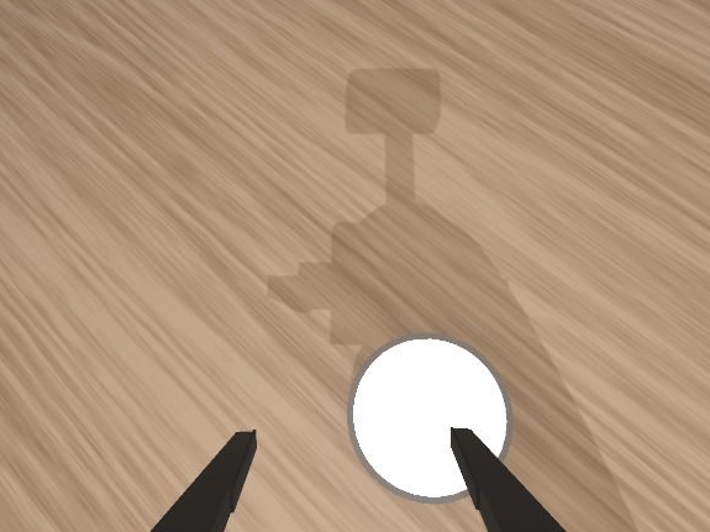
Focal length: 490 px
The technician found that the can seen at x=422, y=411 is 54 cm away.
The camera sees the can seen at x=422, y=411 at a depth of 54 cm.
